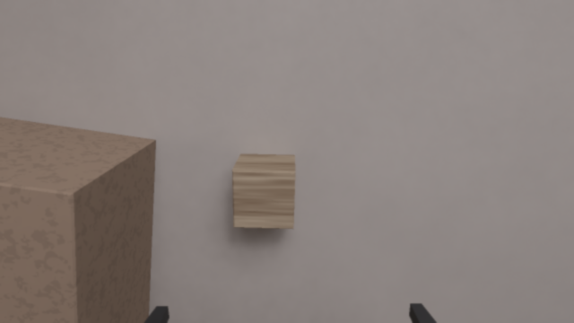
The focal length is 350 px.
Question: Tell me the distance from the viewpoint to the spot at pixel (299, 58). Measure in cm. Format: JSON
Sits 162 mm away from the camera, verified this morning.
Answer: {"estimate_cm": 16.2}

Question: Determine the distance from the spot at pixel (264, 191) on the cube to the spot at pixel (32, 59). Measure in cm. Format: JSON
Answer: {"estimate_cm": 12.4}

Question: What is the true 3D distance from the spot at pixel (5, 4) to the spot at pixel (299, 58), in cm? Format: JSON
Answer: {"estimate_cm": 13.2}

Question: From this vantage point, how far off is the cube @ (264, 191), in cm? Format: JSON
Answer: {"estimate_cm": 15.2}

